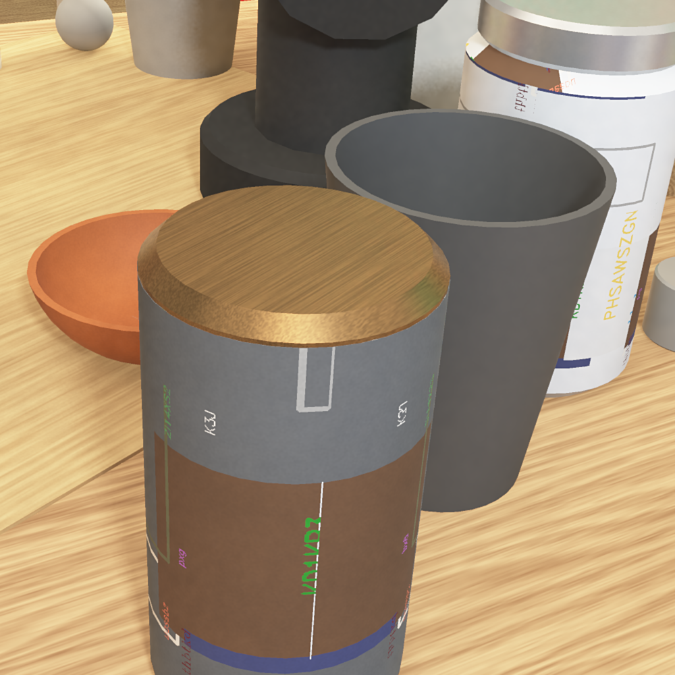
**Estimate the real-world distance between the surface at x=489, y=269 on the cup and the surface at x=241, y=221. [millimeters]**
~80 mm

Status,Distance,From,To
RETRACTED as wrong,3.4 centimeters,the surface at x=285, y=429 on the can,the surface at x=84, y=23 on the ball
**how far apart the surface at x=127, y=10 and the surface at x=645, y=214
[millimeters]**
~388 mm

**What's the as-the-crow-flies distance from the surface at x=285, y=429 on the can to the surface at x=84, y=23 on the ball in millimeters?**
~512 mm

